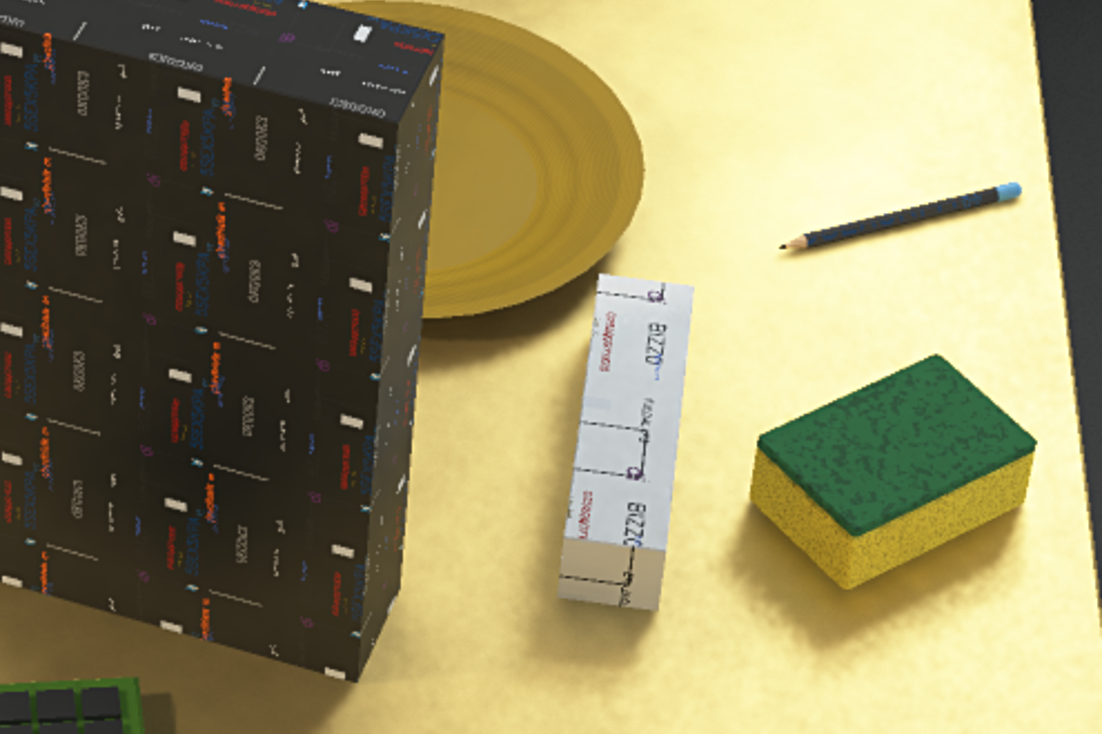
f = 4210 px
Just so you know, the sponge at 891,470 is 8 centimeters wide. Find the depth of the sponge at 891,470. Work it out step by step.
Actual span ~ 8.0 cm (from the question)
Edge pixels: (855, 393), (931, 548)
Span in pixels = sqrt((931 - 855)**2 + (548 - 393)**2) = 173 px
Depth = focal length * actual span / span in pixels = 4210 * 8.0 / 173 = 194.7 cm
